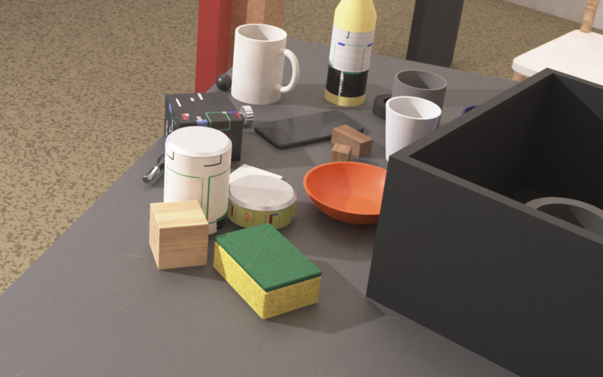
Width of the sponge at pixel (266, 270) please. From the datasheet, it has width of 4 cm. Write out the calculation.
Real size = 4.0 cm (your figure)
There's nothing to calculate: the width is 4.0 cm.
